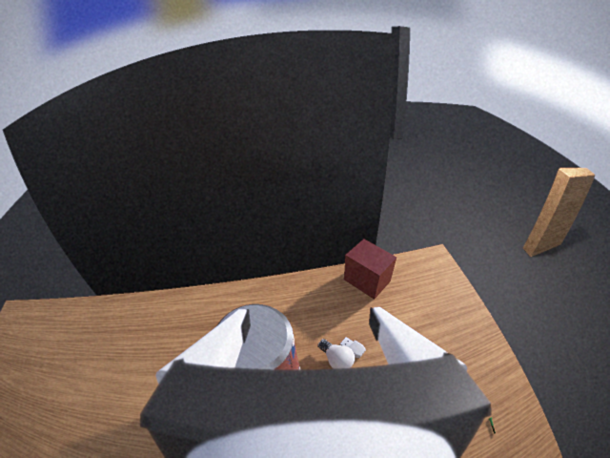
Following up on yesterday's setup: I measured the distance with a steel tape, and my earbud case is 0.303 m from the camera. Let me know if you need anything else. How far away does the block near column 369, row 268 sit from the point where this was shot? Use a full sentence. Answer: The block near column 369, row 268 has a depth from the camera of 0.333 m.
